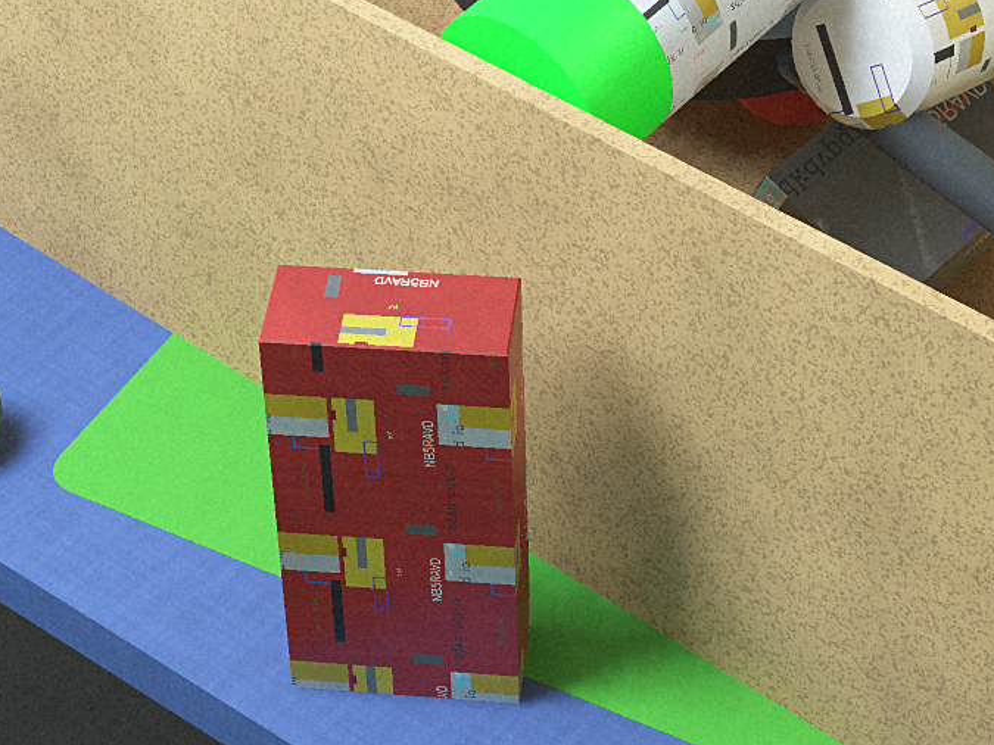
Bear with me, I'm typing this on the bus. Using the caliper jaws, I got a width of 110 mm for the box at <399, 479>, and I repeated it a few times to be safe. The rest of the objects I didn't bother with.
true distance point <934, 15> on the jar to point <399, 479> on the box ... 343 mm.
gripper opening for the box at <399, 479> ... 110 mm.
